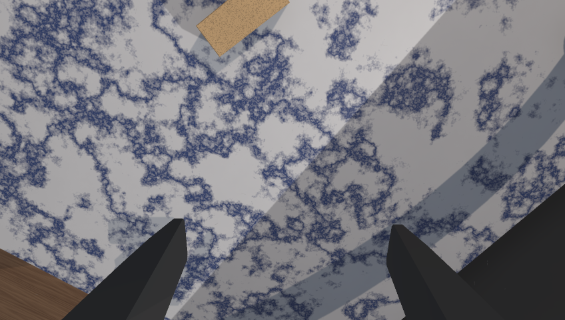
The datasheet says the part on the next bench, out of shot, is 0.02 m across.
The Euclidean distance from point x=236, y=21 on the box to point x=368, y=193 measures 0.292 m.
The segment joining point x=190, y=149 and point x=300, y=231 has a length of 0.199 m.
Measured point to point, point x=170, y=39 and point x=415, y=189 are 0.381 m apart.
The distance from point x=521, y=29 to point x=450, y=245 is 0.313 m.
